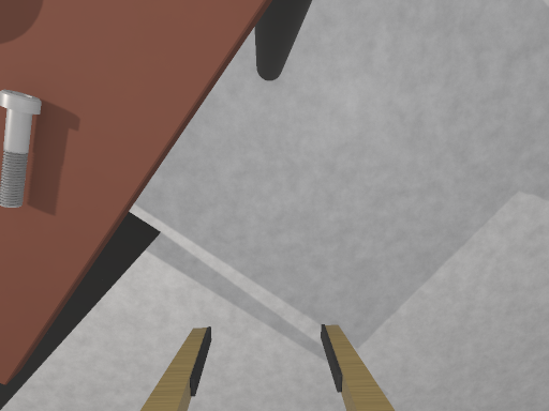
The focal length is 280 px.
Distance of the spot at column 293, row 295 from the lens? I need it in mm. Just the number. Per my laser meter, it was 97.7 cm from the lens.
977
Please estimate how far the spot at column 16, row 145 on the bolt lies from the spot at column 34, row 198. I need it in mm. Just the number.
55
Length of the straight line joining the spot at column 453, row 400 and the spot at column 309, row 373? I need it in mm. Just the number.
641
